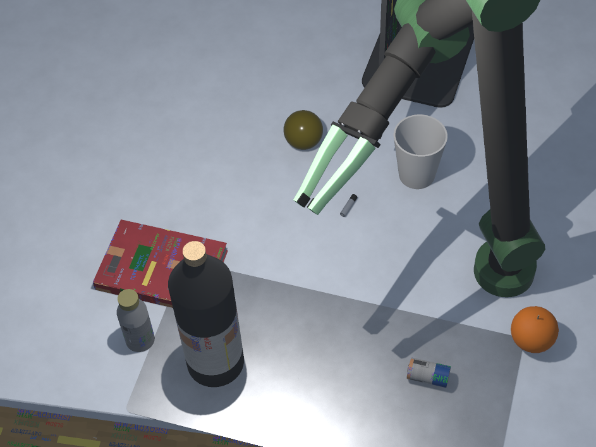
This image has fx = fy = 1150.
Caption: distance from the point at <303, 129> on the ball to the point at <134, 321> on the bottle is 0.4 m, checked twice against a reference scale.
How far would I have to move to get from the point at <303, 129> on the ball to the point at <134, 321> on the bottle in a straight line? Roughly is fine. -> 0.4 m
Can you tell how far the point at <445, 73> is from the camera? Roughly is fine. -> 1.8 m
